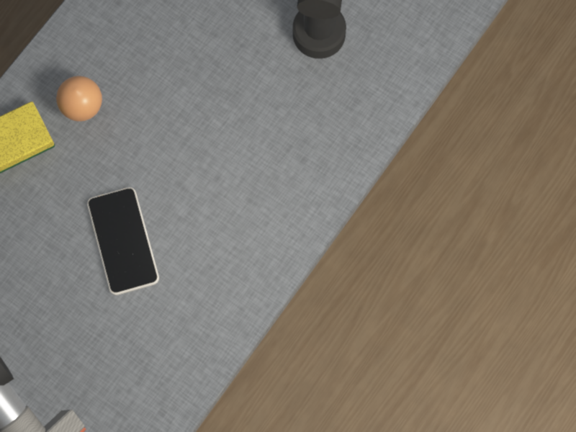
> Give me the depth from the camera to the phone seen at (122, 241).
6.3 feet
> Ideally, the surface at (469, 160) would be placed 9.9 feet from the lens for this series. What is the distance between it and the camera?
9.4 feet
